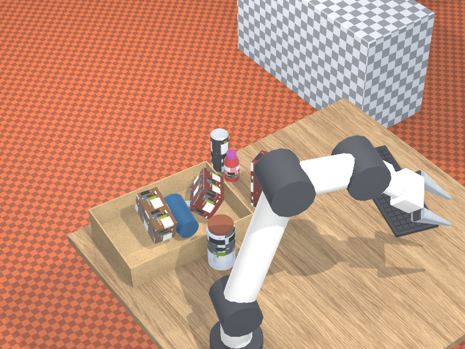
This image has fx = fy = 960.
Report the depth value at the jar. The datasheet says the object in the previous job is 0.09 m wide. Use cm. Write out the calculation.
True size ≈ 7.2 cm
Endpoints: (207, 242), (235, 241)
Size in the image = √((235 − 207)² + (242 − 241)²) = 28 px
Depth = focal length × true size / size in the image = 960 × 7.2 / 28 = 246.9 cm
